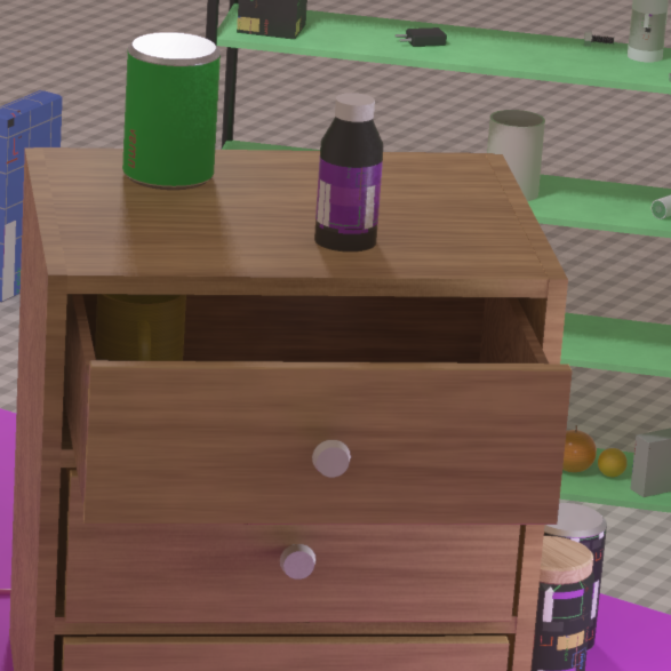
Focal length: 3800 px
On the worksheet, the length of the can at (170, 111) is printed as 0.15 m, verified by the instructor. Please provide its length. 0.15 m
